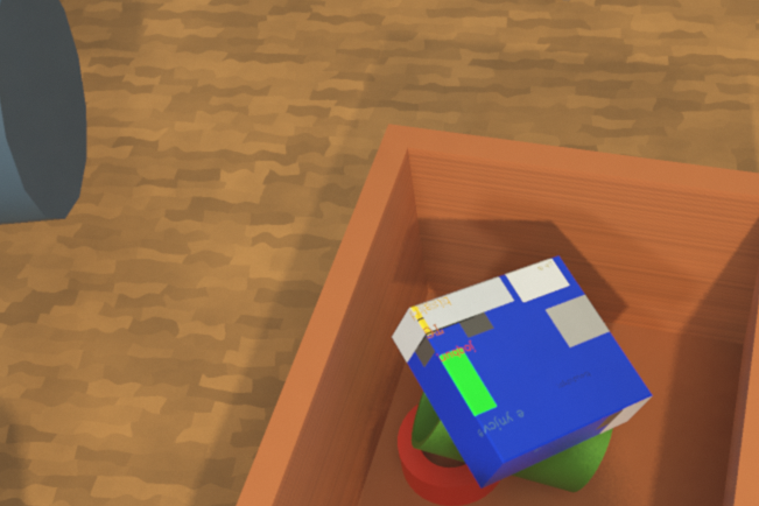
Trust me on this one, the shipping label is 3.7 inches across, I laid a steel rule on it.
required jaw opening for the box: 3.4 inches
